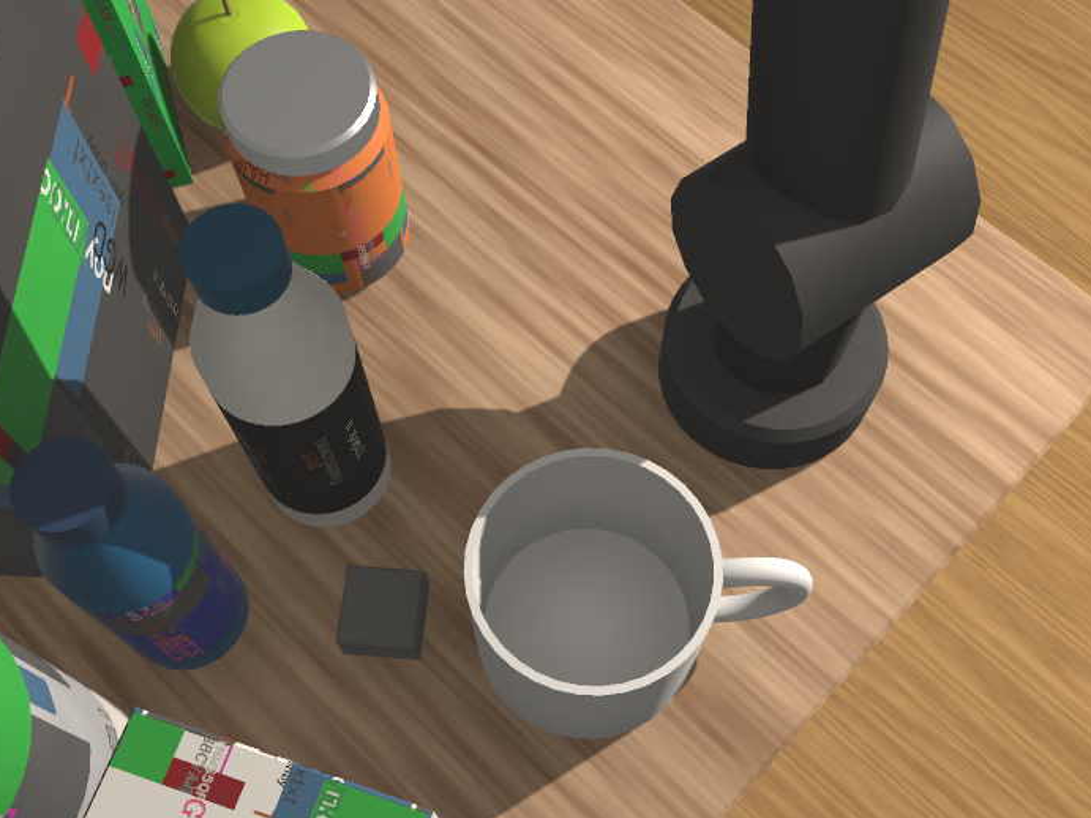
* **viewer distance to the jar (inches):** 17.5
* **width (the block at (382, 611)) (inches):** 1.2
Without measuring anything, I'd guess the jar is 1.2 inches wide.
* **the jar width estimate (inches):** 2.4
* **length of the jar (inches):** 4.3
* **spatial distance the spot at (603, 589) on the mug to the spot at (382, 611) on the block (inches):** 3.4
